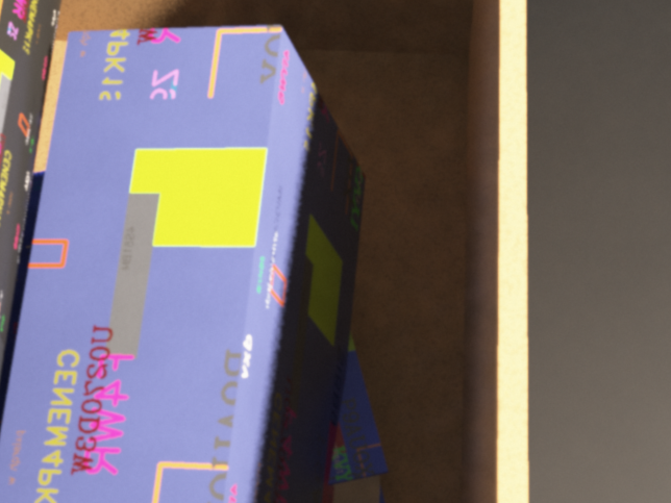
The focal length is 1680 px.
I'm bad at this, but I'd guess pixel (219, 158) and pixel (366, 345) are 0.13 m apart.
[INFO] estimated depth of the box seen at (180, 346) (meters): 0.416
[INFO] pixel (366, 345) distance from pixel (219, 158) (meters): 0.133
